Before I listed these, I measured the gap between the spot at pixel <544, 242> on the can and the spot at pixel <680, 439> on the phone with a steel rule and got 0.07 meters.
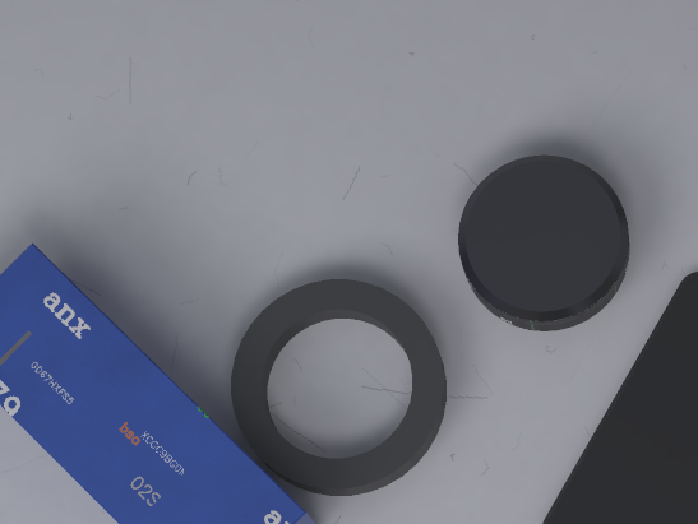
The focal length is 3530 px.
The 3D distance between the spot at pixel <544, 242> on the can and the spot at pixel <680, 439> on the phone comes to 0.07 meters.
